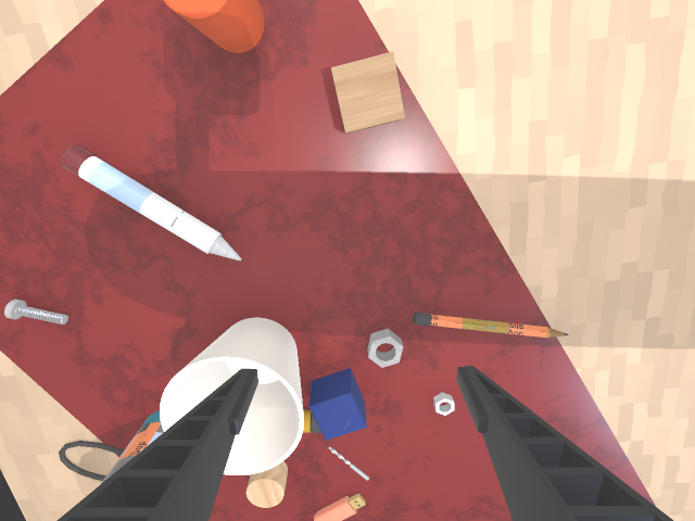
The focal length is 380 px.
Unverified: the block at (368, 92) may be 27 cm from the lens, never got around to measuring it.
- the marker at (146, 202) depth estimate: 26 cm
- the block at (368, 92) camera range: 22 cm
